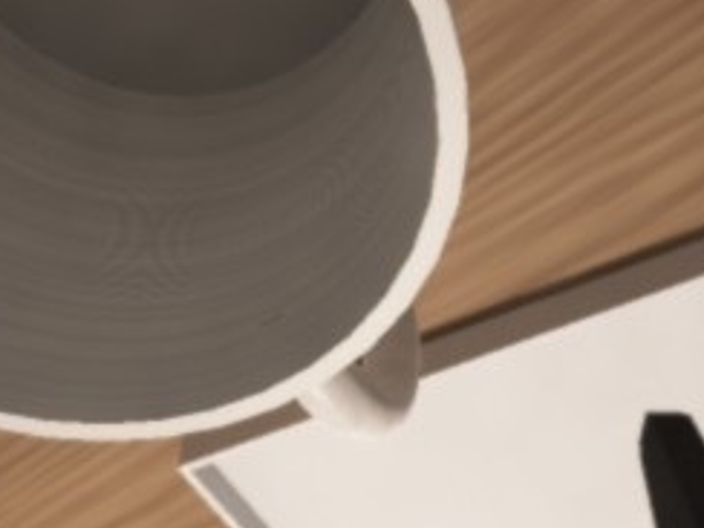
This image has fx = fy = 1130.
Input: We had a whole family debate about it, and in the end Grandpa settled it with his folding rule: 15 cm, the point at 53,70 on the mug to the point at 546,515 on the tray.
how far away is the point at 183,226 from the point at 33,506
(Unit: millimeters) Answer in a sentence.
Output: I get 131 millimeters.
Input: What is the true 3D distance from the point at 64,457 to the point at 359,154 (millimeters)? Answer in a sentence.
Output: I get 137 millimeters.
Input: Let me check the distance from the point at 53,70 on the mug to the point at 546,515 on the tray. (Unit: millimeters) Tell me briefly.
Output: 150 millimeters
